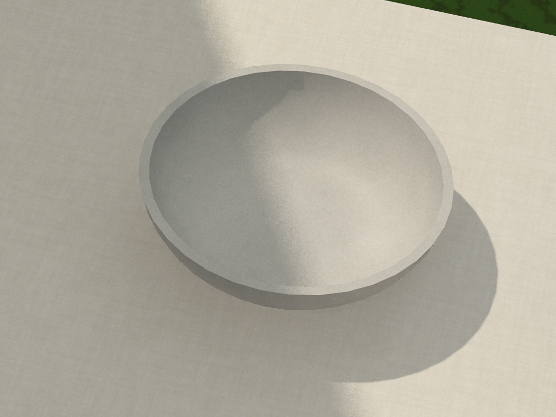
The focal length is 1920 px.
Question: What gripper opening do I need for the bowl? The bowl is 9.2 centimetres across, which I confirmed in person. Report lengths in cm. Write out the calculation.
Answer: Real size ≈ 9.2 cm (from the question)
Answer: 9.2 cm
